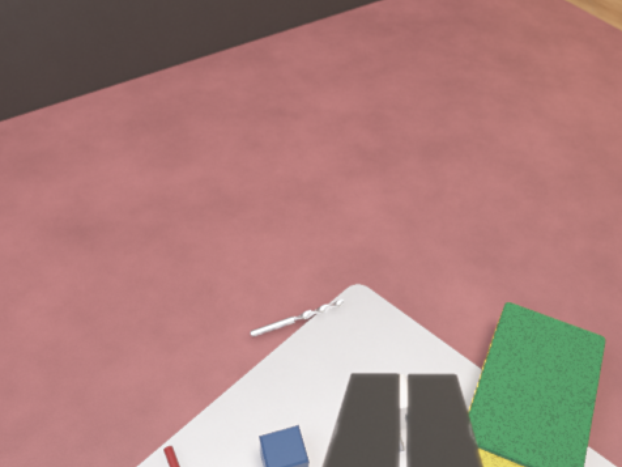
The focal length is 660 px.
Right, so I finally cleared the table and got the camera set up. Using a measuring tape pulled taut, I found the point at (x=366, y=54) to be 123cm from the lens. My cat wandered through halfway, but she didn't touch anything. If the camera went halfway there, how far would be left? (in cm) 61.5
